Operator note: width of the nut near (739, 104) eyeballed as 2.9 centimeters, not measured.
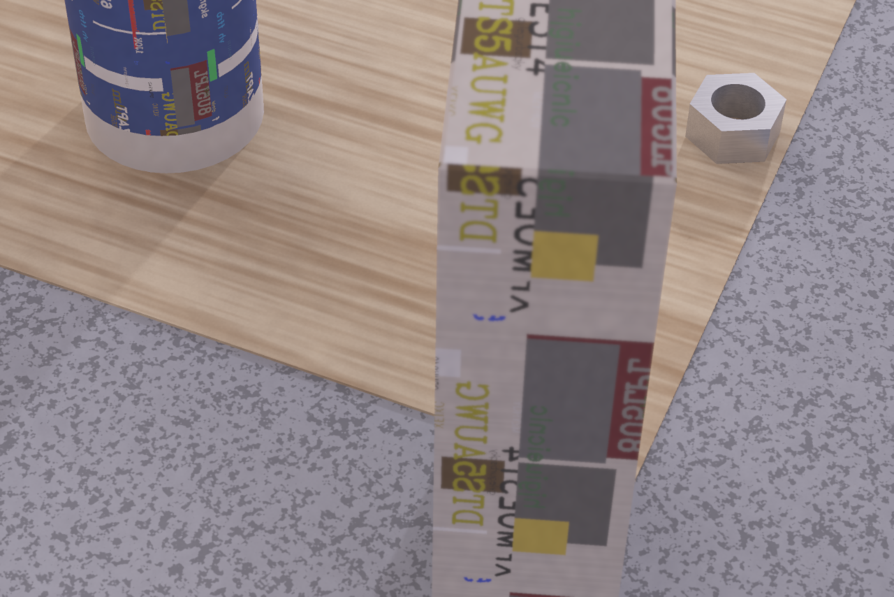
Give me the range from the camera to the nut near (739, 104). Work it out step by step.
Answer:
Real size: about 2.8 cm
Edge pixels: (688, 111), (781, 125)
Size in pixels = sqrt((781 - 688)^2 + (125 - 111)^2) = 94 px
Focal length: about 1910 px
Distance = focal length * real size / size in pixels = 1910 * 2.8 / 94 = 56.9 cm
